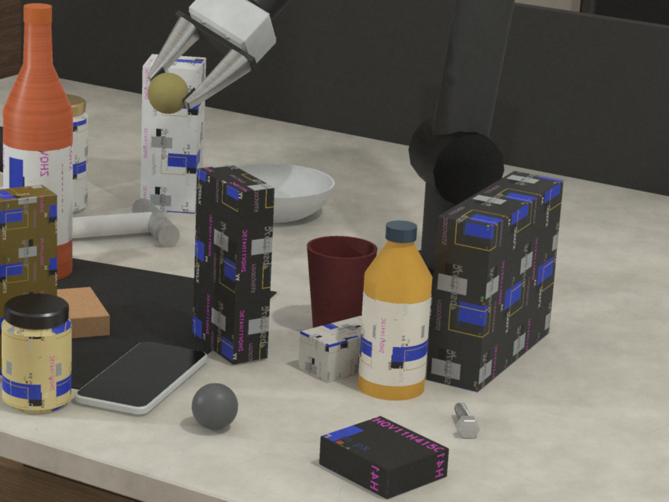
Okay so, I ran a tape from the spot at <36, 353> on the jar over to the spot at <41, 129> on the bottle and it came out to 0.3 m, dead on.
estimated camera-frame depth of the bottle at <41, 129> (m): 1.6
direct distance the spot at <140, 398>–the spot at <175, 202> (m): 0.5
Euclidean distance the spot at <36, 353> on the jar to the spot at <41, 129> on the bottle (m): 0.3
